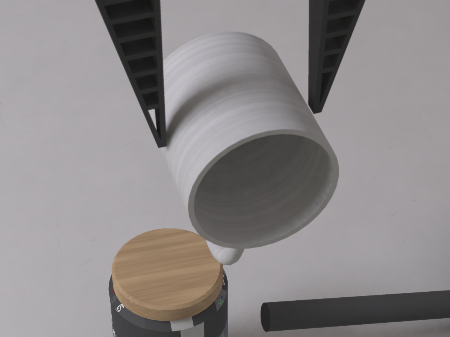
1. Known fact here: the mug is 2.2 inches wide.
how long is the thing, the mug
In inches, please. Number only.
3.3
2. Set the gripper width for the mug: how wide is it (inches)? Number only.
2.2
